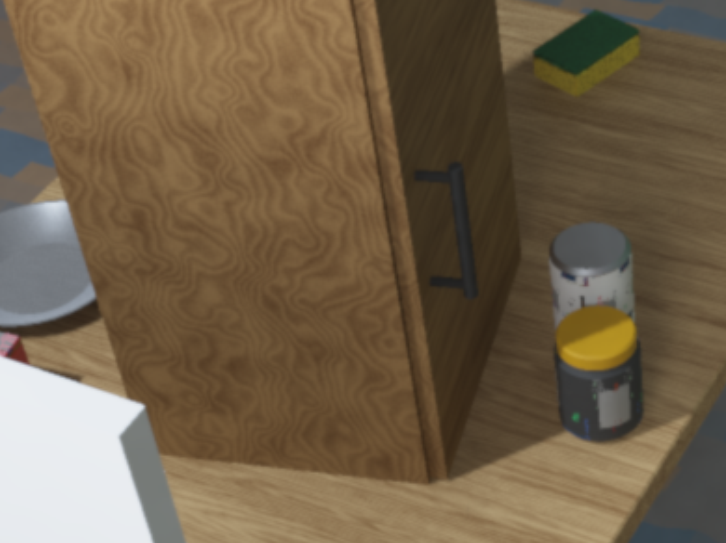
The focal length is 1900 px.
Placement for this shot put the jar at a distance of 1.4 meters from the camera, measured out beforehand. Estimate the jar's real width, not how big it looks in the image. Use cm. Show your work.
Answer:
Depth = 140.0 cm (given)
Edge pixels: (557, 376), (641, 369)
Size in pixels = √((641 − 557)² + (376 − 369)²) = 84 px
Real size = depth × size in pixels / focal length = 140.0 × 84 / 1900 = 6.2 cm
